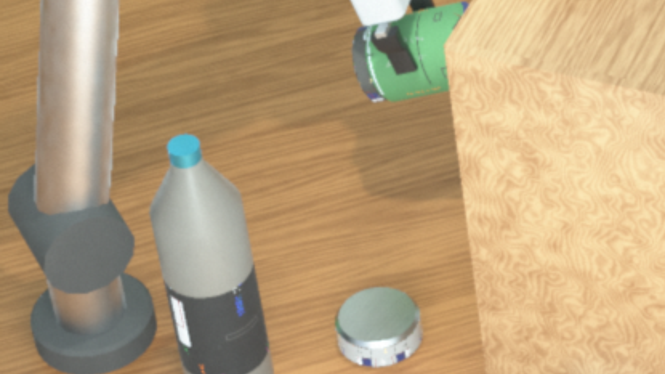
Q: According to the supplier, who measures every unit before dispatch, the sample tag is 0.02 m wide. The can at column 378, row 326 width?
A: 0.08 m
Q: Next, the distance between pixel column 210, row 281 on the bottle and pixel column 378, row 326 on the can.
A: 0.21 m
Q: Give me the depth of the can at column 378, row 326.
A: 3.45 m
